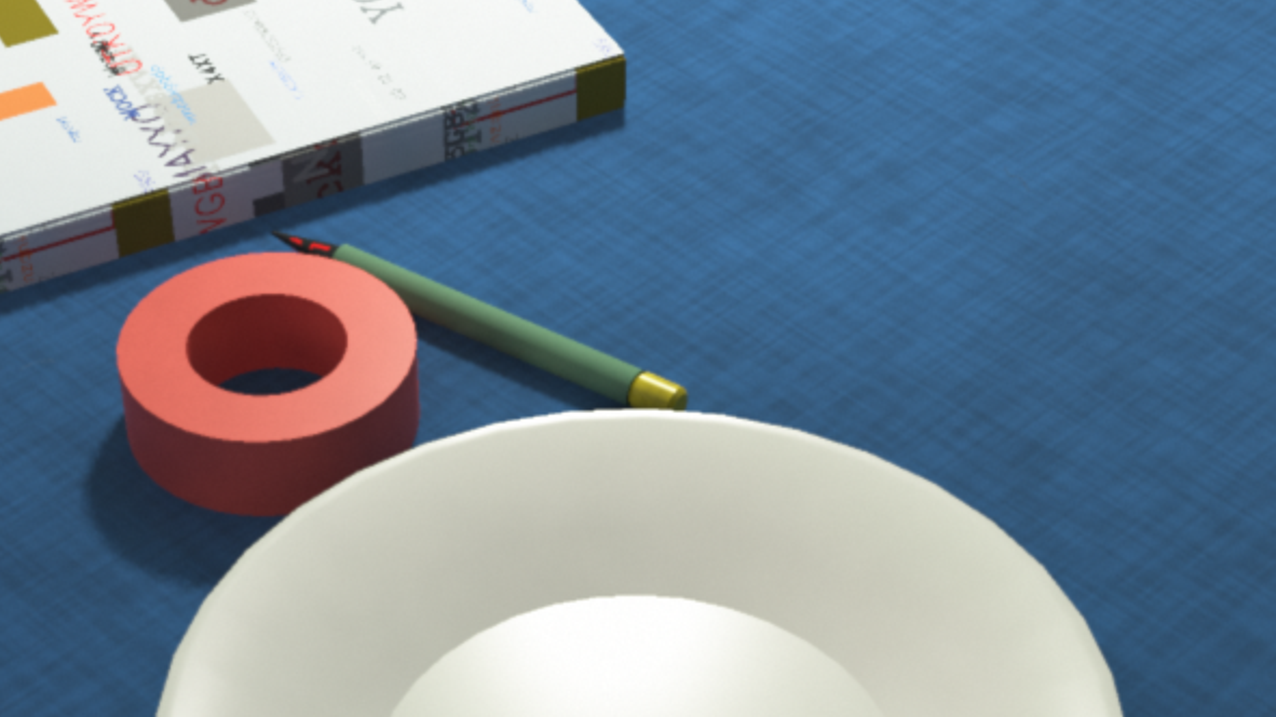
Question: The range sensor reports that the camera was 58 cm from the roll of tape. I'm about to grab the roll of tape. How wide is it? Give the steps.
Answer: Distance from the camera = 58.0 cm (given)
Edge pixels: (121, 384), (417, 384)
Apparent size = 417 - 121 = 296 px
Focal length ≈ 2990 px
Physical size = distance from the camera × apparent size / focal length = 58.0 × 296 / 2990 = 5.7 cm
